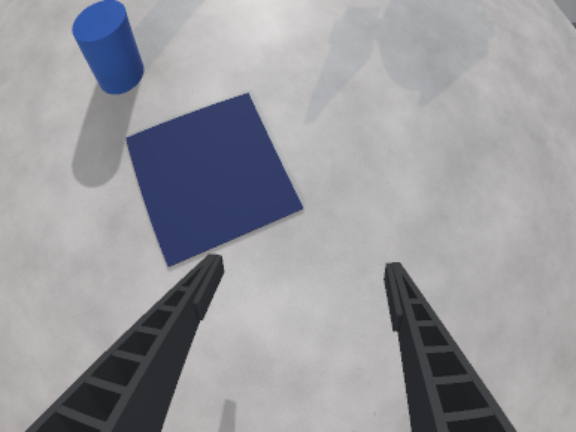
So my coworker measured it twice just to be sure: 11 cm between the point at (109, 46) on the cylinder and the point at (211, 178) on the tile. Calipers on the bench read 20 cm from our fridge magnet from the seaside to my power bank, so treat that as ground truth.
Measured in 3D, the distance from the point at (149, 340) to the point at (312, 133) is 18.2 cm.
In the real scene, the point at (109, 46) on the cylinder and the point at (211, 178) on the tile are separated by 11 cm, point to point.
